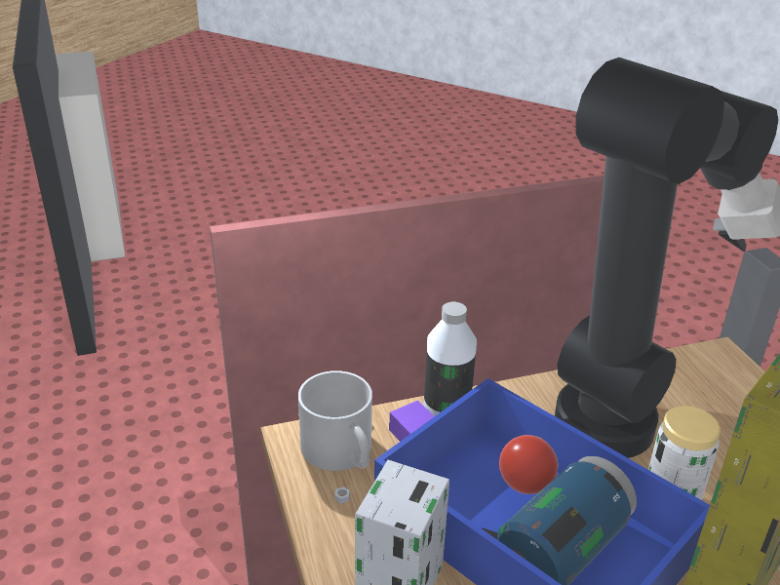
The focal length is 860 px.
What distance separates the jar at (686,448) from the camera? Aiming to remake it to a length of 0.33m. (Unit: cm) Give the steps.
Physical size ≈ 8.6 cm
Edge pixels: (674, 483), (697, 408)
Size in the image = sqrt((697 - 674)^2 + (483 - 408)^2) = 78 px
Depth = focal length * physical size / size in the image = 860 * 8.6 / 78 = 94.8 cm
